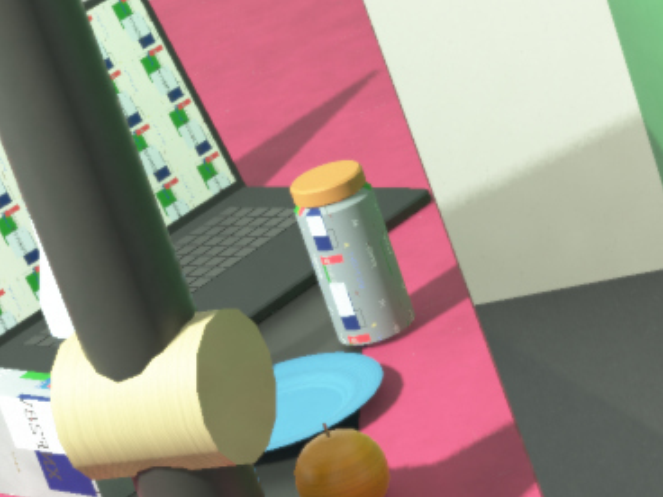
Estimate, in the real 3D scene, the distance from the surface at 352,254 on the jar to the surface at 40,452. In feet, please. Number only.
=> 0.9
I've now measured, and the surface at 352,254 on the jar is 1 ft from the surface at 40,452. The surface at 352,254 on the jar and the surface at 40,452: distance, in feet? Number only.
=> 1
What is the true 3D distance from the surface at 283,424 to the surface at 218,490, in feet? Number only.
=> 1.1
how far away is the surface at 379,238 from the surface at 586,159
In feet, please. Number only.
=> 8.5
